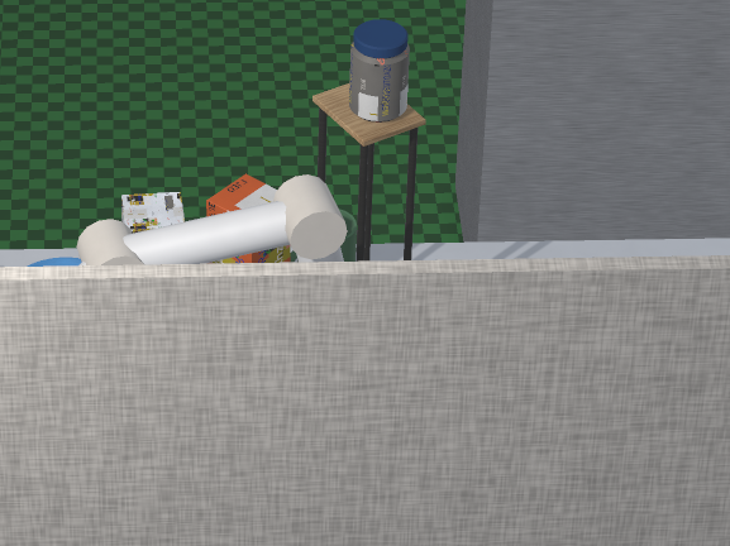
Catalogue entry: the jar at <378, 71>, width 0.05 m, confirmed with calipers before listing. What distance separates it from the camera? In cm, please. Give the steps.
Actual size = 5.0 cm, as given
Opposite edges: (351, 69), (408, 71)
Size in the image = √((408 - 351)² + (71 - 69)²) = 57 px
Focal length ≈ 3150 px
Depth = focal length · actual size / size in the image = 3150 · 5.0 / 57 = 276.3 cm
